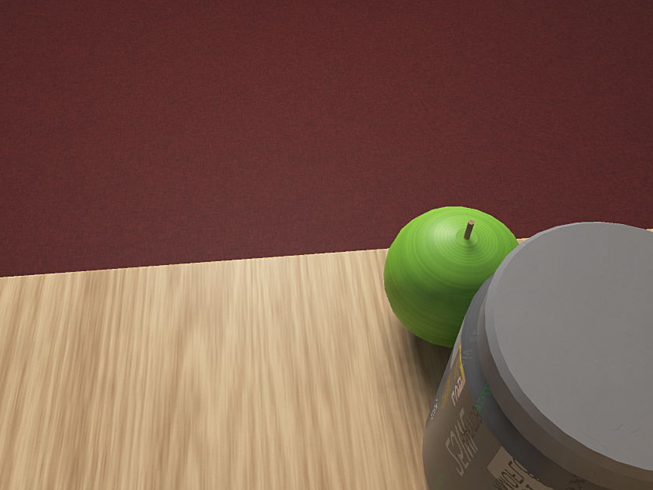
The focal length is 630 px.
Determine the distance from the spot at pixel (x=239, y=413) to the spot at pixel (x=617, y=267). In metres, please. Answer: 0.169
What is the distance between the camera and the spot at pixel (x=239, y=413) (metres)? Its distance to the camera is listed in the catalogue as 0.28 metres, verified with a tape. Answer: 0.28
